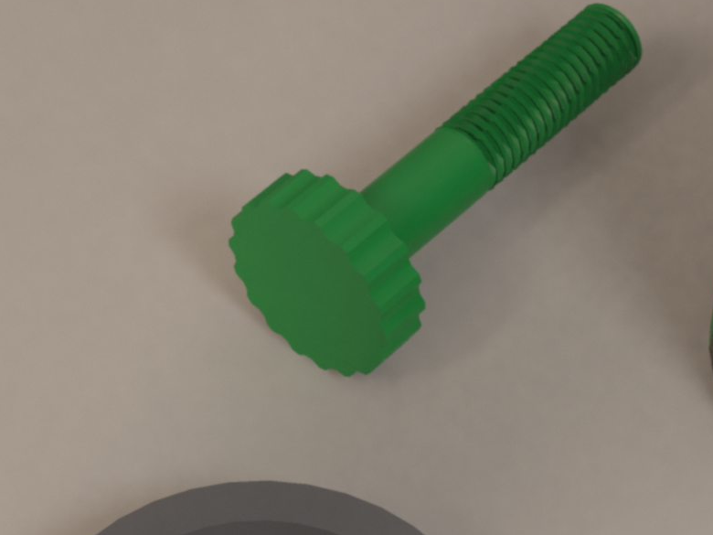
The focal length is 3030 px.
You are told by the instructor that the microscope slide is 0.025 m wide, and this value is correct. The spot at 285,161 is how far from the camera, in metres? Around 0.753 m.
